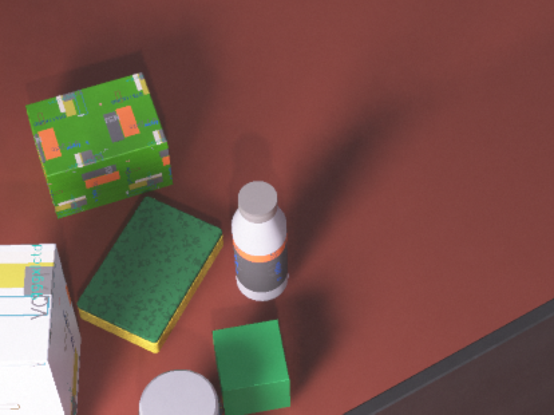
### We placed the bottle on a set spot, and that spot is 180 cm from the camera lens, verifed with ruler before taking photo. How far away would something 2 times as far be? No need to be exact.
360 cm.

